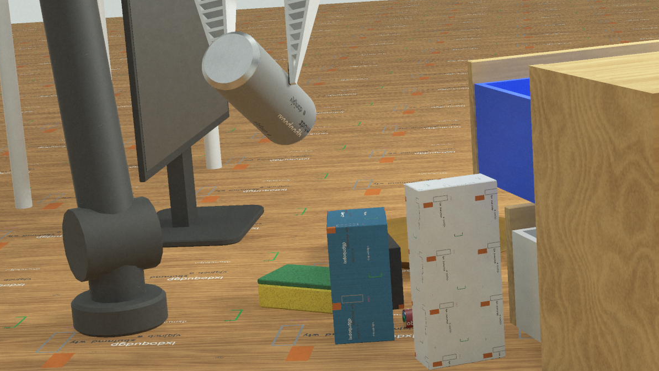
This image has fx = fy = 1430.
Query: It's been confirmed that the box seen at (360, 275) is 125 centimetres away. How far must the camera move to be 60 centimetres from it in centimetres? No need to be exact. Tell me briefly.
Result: Going by the figure you gave, it's 65 centimetres.
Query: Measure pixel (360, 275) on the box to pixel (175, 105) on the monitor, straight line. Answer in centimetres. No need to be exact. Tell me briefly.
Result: 49 centimetres
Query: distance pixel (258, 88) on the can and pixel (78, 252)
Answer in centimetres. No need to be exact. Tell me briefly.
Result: Straight line: 42 centimetres.
